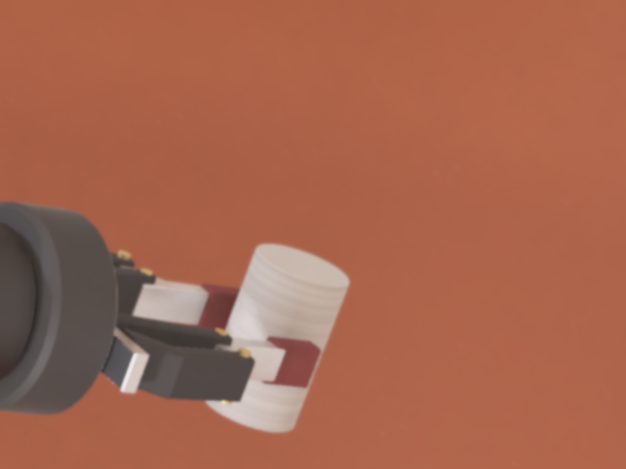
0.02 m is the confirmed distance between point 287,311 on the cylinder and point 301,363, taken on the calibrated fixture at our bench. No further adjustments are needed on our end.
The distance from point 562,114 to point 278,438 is 0.31 m.
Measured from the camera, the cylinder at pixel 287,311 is 1.32 m away.
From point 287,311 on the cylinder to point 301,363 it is 0.02 m.
